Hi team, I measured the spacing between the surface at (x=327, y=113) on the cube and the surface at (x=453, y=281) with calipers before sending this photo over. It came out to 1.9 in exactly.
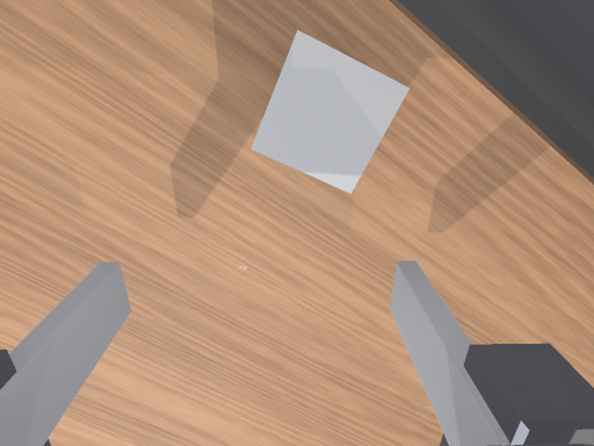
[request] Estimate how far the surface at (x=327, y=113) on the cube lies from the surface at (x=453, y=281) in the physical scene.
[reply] From what you told me, 1.9 in.
